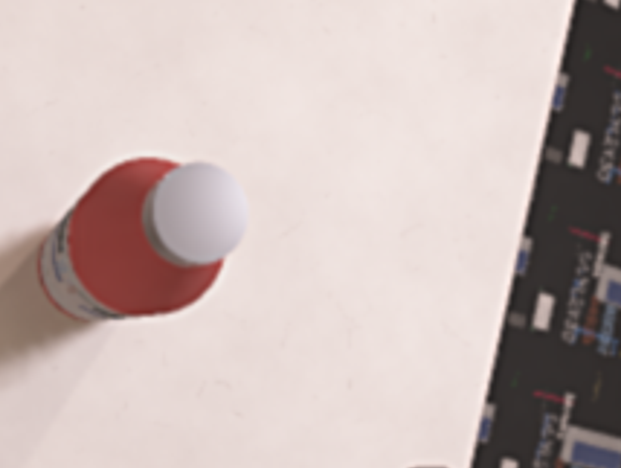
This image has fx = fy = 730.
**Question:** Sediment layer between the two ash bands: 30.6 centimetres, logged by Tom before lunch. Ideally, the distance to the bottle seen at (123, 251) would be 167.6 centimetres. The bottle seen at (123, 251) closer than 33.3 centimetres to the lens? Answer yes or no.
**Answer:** yes

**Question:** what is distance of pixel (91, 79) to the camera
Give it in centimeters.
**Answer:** The camera is 39.6 centimetres from pixel (91, 79).

